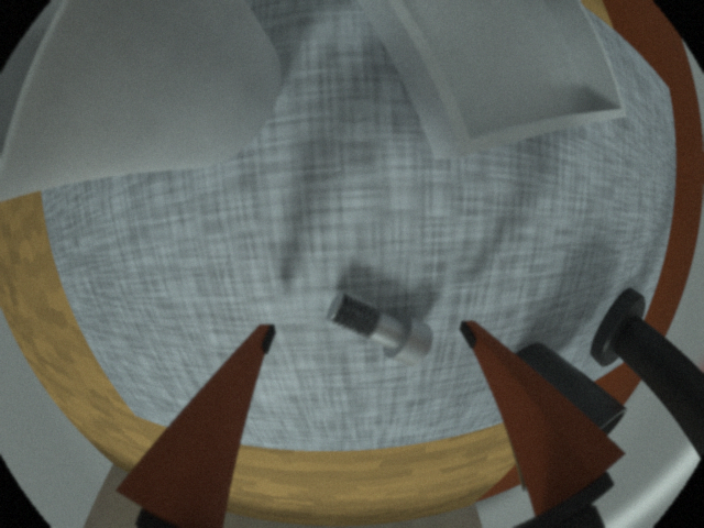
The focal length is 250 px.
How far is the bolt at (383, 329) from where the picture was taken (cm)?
11.3 centimeters.

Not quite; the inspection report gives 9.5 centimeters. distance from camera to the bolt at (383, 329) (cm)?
9.5 centimeters.

